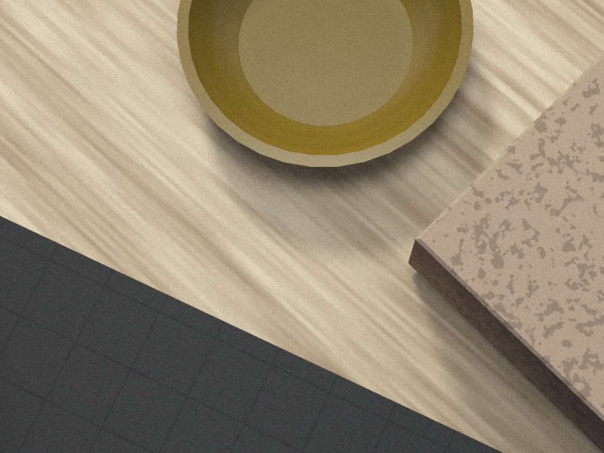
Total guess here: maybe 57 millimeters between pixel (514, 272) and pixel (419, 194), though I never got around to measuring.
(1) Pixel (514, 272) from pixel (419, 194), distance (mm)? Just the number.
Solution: 47
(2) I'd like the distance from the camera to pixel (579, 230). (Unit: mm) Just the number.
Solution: 238
